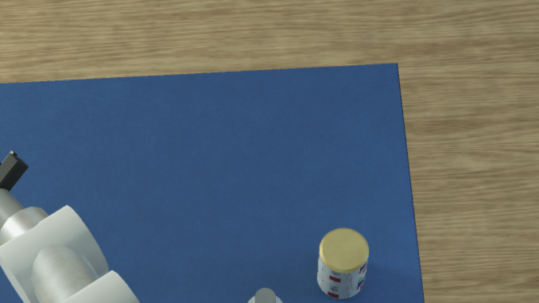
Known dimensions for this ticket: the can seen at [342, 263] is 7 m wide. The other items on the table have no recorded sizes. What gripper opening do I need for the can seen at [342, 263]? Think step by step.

7 m can't be right, so I'll go by the picture.
Distance from the camera ≈ 217.7 cm
Opposite edges: (318, 261), (365, 265)
Size in pixels = √((365 - 318)² + (265 - 261)²) = 47 px
Focal length ≈ 1460 px
Actual size = distance from the camera × size in pixels / focal length = 217.7 × 47 / 1460 = 7.0 cm
